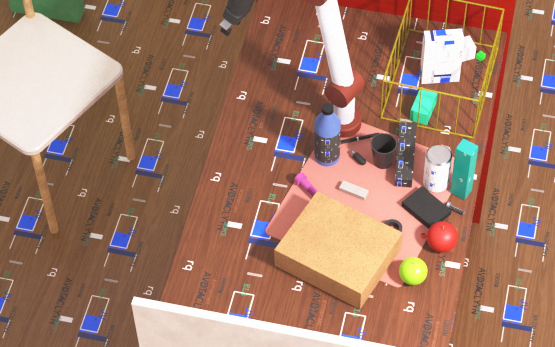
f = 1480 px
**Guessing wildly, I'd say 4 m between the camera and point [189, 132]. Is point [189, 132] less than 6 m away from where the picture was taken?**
Yes.

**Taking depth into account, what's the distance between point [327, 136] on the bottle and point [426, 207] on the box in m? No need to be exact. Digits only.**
0.3

